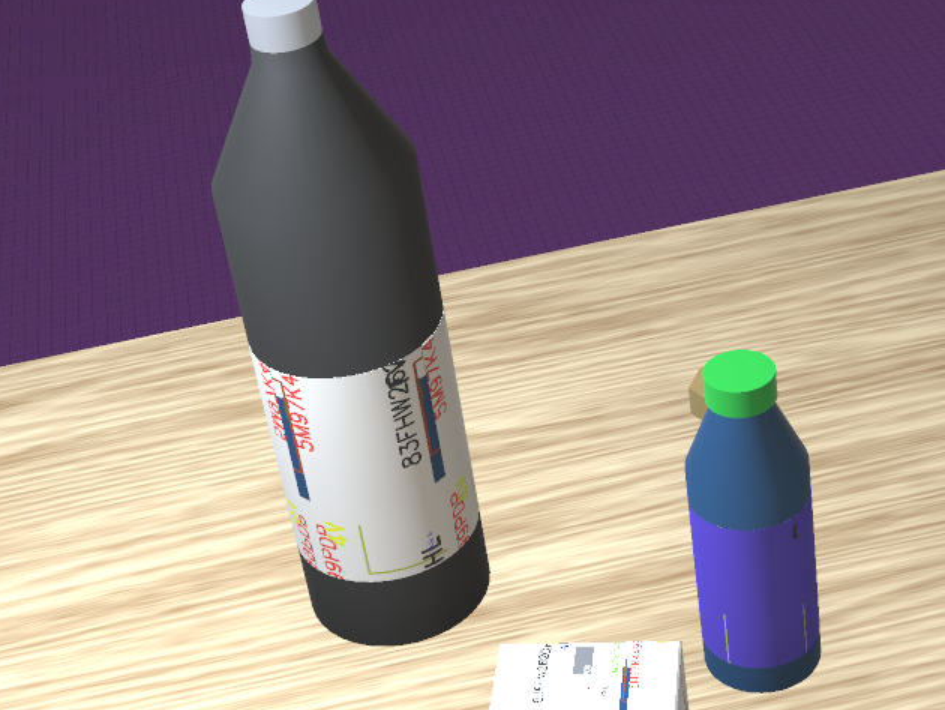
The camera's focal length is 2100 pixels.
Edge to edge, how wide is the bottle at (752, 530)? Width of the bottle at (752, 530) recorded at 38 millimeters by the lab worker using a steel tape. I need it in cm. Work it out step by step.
Physical size = 3.8 cm (from the question)
There's nothing to calculate: the width is 3.8 cm.
